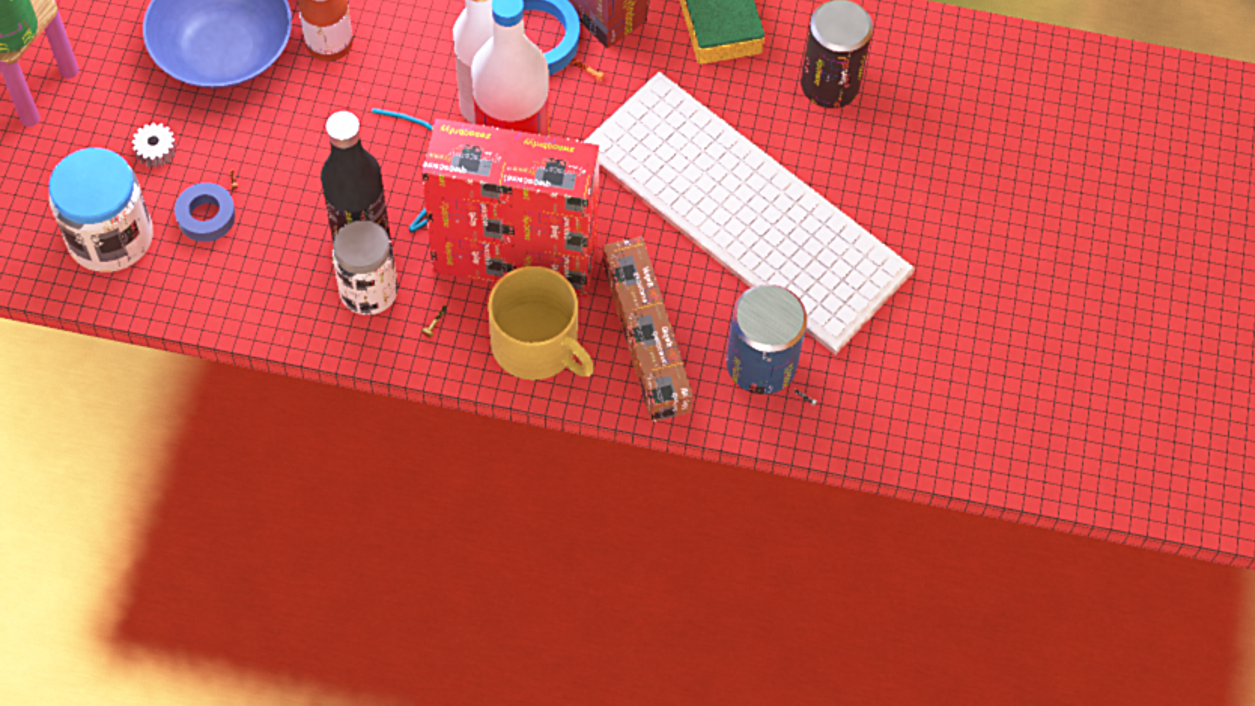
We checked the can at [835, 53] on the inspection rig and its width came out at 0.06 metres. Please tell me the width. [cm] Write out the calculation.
True span: about 6.0 cm (given)
There's nothing to calculate: the width is 6.0 cm.
